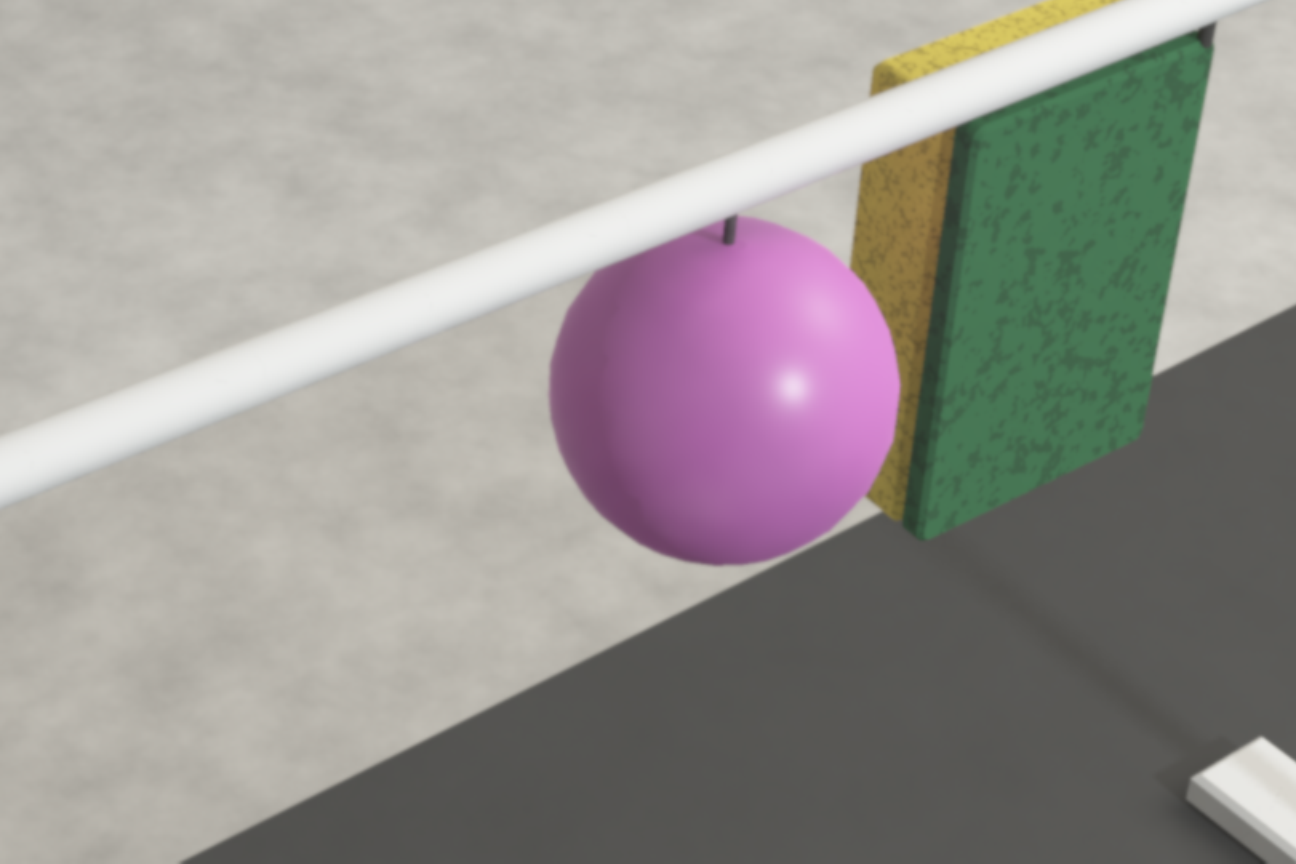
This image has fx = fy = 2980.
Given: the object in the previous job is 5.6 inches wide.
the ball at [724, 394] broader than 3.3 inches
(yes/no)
No.
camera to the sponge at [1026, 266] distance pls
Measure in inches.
20.6 inches.
